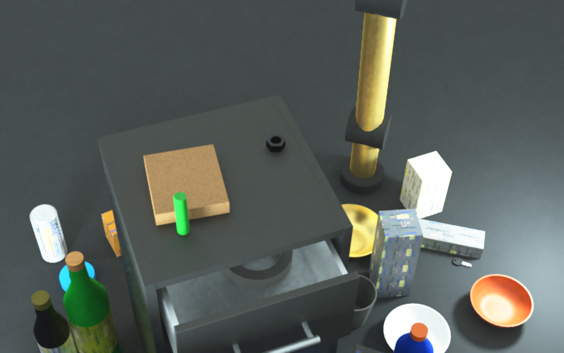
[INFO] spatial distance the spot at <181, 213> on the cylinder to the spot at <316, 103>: 40 in.
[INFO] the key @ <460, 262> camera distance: 68 in.
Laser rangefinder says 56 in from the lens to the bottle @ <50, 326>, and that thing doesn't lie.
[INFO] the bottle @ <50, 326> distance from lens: 56 in.
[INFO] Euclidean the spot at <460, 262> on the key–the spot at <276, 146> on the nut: 27 in.
